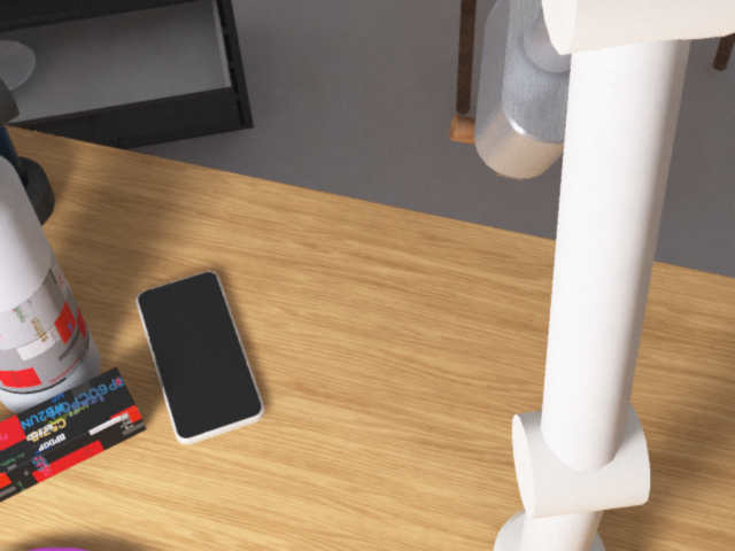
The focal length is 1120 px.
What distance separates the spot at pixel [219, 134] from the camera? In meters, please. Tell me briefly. Around 2.236m.
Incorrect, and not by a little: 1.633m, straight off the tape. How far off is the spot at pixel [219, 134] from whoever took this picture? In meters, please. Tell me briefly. That's given as 1.633m.
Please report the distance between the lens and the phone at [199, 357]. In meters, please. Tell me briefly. It's 0.679m away.
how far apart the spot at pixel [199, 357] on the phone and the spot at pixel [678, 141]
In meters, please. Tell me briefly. I get 1.093m.
